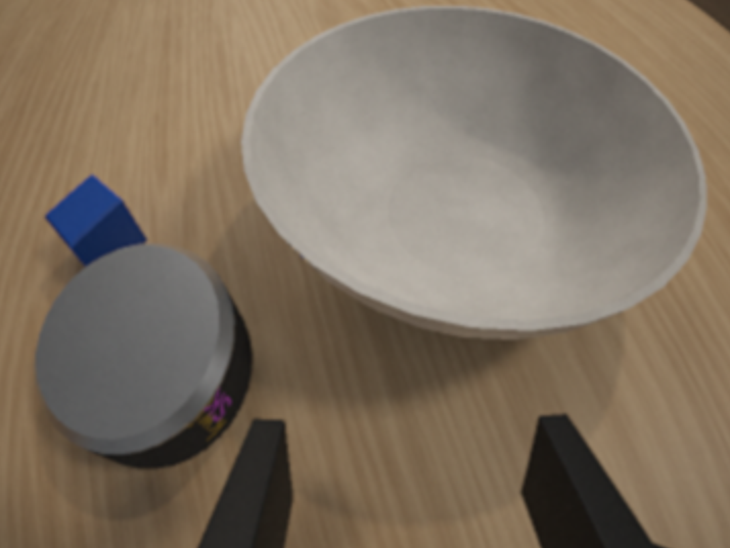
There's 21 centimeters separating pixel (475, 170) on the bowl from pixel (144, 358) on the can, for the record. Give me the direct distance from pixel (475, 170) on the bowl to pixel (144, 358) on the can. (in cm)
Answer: 21
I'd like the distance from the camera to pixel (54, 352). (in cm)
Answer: 18.2
